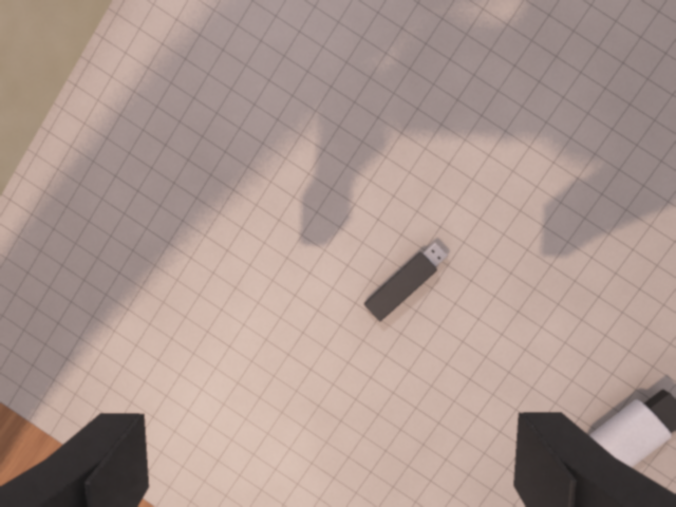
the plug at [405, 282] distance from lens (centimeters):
20.2
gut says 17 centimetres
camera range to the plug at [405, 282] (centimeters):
20.2
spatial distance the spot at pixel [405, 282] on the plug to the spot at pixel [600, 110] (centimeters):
10.4
